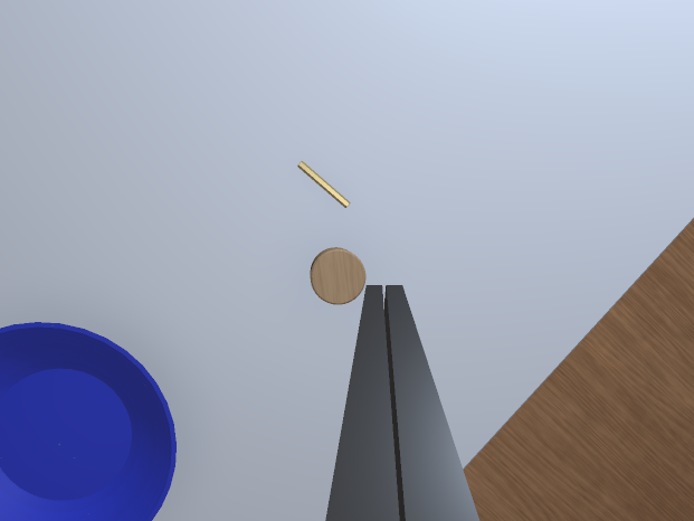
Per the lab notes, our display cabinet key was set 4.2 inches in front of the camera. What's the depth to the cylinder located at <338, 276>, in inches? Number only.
11.4
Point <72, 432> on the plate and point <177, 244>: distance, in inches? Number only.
5.6
